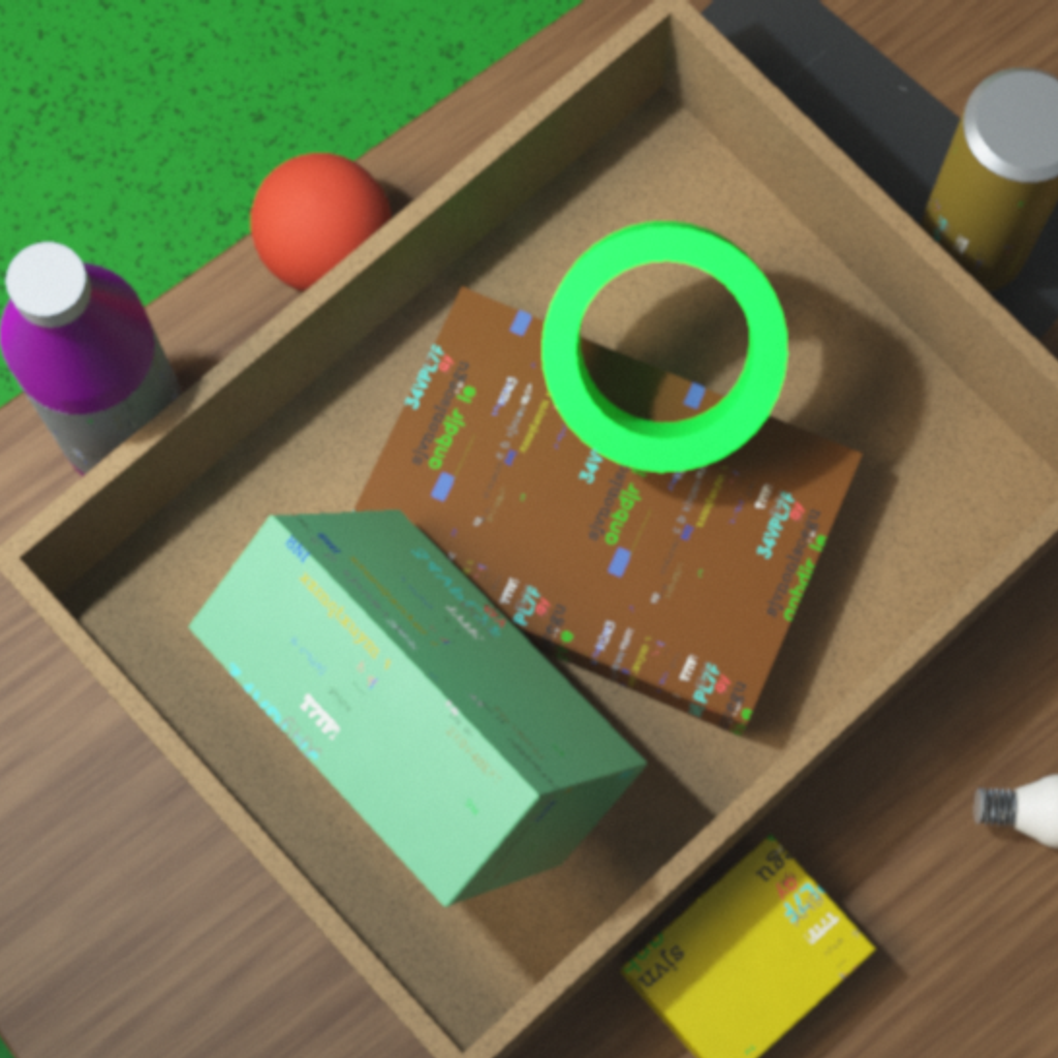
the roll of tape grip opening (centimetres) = 10.3
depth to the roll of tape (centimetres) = 99
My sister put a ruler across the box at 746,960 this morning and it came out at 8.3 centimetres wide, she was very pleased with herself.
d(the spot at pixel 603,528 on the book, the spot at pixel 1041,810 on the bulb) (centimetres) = 21.5
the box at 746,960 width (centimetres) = 8.3
